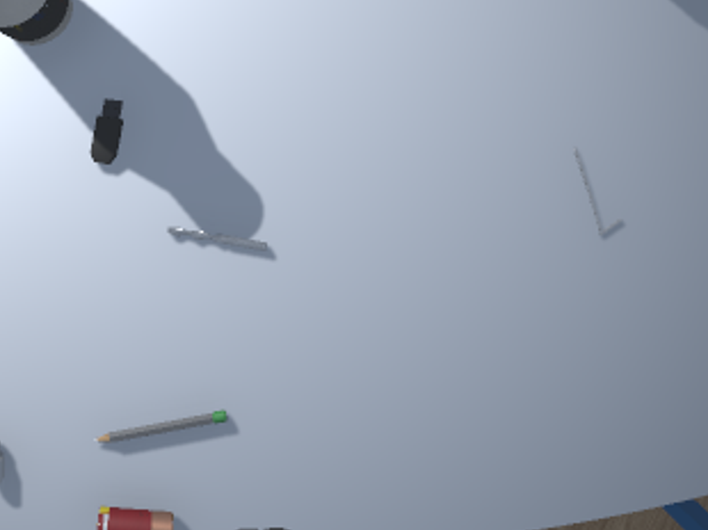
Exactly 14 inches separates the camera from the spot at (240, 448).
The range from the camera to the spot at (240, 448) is 14 inches.
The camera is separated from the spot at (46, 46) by 10.5 inches.
